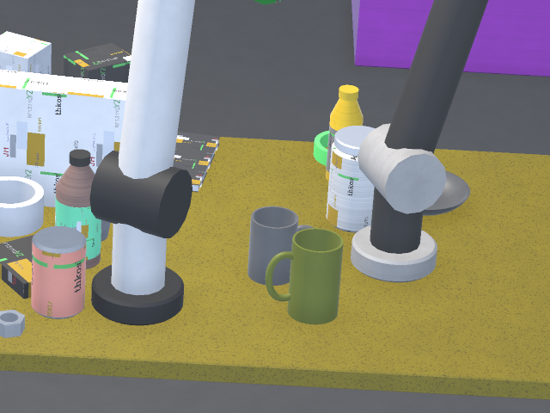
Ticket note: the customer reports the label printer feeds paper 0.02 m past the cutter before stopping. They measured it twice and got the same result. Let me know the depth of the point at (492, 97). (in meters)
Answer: 6
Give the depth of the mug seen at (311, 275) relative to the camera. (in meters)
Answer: 3.4
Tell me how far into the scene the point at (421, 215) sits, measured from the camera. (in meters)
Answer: 3.6
